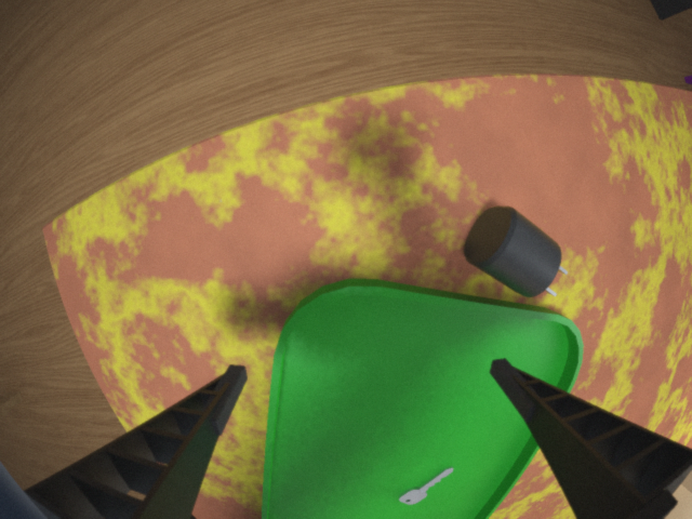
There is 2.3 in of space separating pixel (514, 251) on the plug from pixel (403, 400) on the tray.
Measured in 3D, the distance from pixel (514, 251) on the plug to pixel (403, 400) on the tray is 2.3 in.
